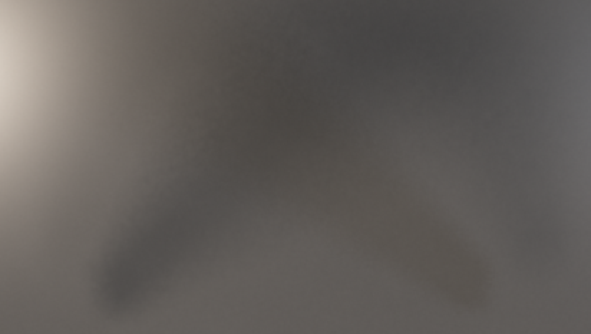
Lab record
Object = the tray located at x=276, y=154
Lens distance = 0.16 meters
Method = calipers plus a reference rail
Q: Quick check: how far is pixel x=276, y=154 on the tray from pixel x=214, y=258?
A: It comes to 0.02 meters.
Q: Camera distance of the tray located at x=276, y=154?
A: Based on your figure, 0.16 meters.
